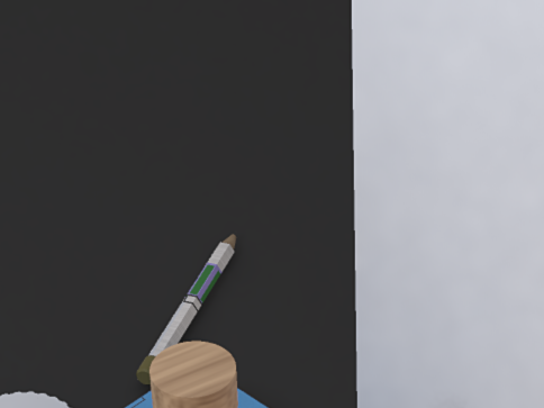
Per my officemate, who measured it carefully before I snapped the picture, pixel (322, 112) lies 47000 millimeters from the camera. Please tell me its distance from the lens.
It looks closer to 1295 millimeters, so I'd double-check that 47000 millimeters.
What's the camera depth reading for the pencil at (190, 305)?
It's 1137 millimeters away.
